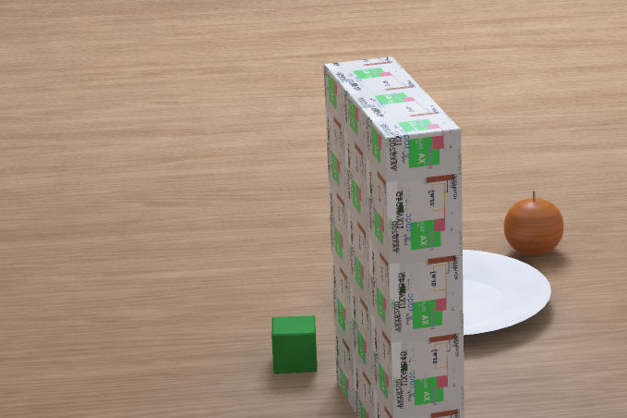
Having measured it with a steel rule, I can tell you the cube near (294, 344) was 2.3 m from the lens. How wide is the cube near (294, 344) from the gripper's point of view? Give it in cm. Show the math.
Depth = 230.0 cm, as given
Edges: (273, 345), (316, 343)
Apparent size = sqrt((316 - 273)**2 + (345 - 343)**2) = 43 px
Focal length ~ 2060 px
Physical size = depth * apparent size / focal length = 230.0 * 43 / 2060 = 4.8 cm
